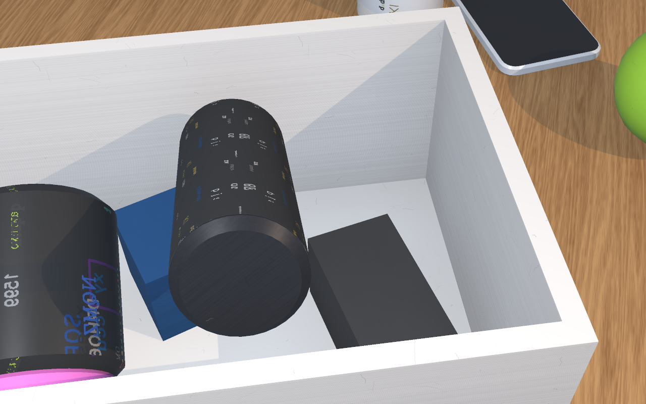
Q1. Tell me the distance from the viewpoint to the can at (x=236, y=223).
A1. 285 mm

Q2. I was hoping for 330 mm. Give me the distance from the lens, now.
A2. 285 mm

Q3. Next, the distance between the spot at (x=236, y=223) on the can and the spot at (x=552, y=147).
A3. 291 mm

